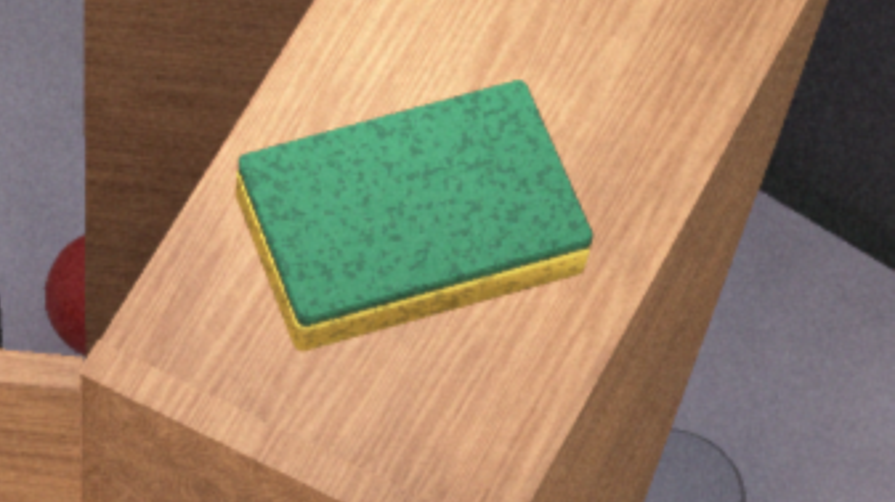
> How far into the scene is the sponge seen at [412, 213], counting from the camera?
Maybe 1056 millimetres.
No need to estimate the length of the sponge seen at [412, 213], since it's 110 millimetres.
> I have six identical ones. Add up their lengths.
That comes to 660 millimetres.
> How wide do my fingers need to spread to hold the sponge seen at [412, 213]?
73 millimetres
